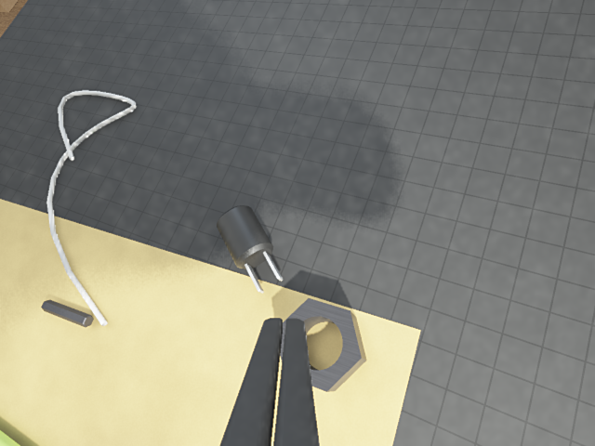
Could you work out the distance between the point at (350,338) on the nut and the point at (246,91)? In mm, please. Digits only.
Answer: 198
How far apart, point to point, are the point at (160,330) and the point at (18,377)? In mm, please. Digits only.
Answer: 107
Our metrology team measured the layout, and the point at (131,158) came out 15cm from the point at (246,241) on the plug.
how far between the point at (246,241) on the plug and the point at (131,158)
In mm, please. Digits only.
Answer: 150
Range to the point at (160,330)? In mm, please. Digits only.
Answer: 247
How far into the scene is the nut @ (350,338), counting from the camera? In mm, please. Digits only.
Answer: 191
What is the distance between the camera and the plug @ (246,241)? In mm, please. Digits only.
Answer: 227
